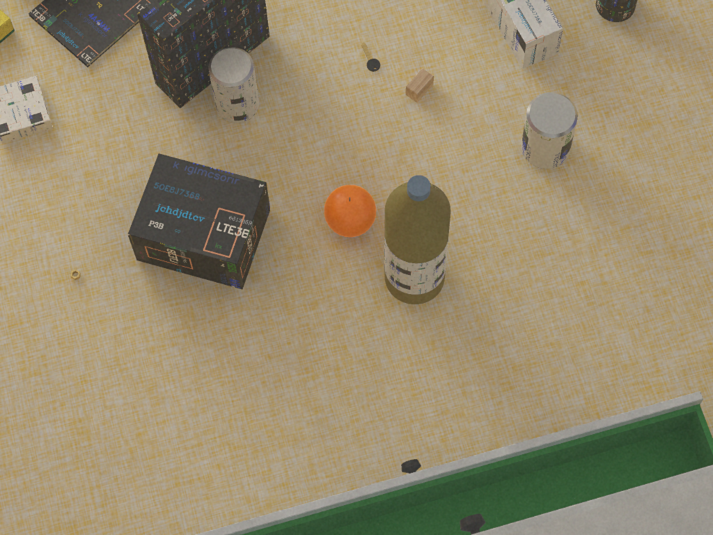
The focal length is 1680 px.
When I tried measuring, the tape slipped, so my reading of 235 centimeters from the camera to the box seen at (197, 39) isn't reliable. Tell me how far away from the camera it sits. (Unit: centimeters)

I'd say 244 centimeters.

